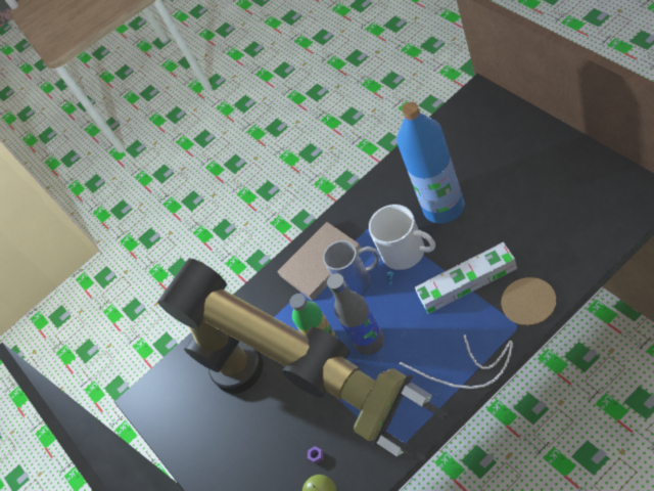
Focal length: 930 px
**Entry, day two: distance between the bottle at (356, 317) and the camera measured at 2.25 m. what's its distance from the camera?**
Depth: 2.25 m.

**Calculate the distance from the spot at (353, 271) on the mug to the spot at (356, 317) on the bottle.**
I get 0.2 m.

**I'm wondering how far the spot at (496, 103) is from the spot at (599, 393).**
Straight line: 1.03 m.

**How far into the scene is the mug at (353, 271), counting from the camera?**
The camera is 2.42 m from the mug at (353, 271).

